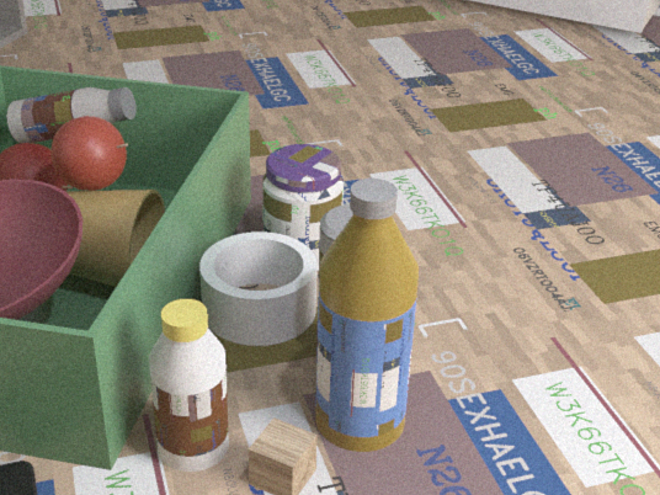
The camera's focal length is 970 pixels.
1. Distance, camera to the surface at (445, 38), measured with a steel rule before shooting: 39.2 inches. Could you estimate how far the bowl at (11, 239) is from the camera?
Around 23.3 inches.
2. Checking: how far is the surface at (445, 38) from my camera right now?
39.2 inches.
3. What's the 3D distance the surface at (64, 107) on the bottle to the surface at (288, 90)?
Around 10.9 inches.
